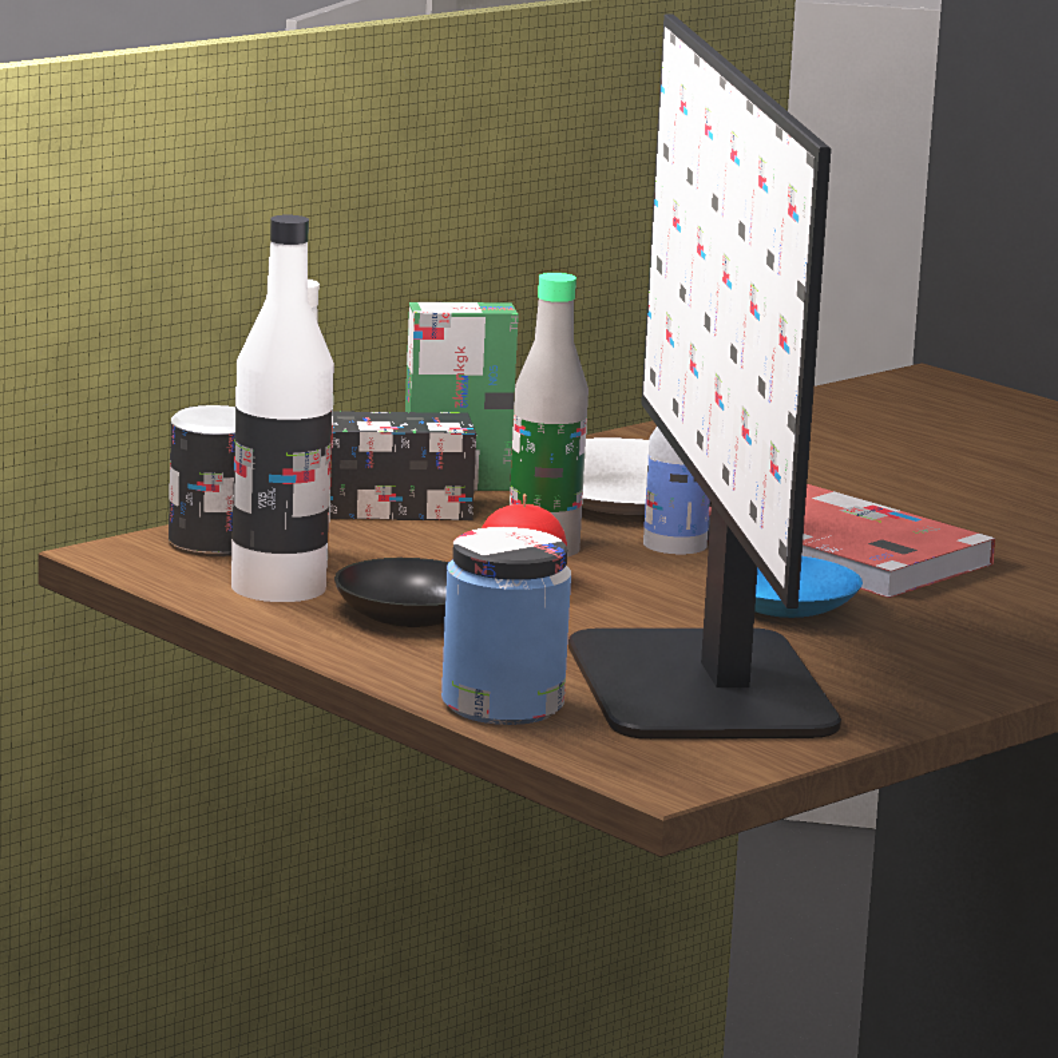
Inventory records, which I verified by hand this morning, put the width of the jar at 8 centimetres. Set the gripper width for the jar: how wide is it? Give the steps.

Actual size ≈ 8.0 cm, as given
So the width is 8.0 cm.
